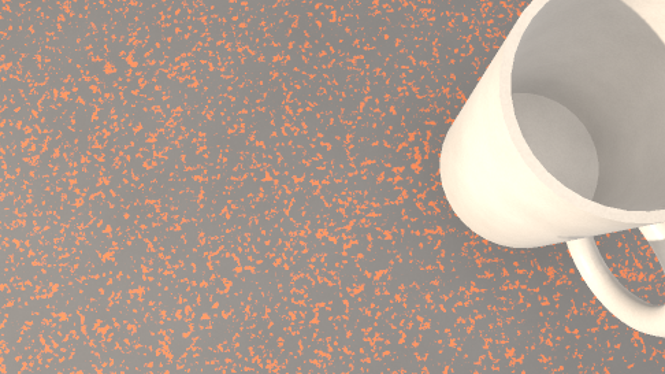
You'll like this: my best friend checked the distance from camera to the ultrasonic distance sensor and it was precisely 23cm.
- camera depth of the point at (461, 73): 25.8cm
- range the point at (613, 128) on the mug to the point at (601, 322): 8cm
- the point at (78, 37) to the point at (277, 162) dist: 10.5cm
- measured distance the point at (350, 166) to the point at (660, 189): 11.9cm
